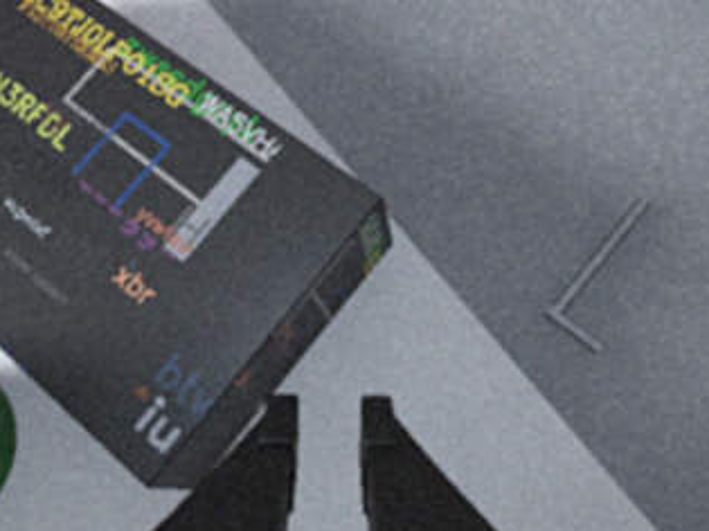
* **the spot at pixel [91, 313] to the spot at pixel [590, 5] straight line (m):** 0.212
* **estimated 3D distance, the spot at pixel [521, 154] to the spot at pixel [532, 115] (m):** 0.016
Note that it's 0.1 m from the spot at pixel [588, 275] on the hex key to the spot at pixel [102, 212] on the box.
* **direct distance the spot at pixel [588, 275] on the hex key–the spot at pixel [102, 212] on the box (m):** 0.1
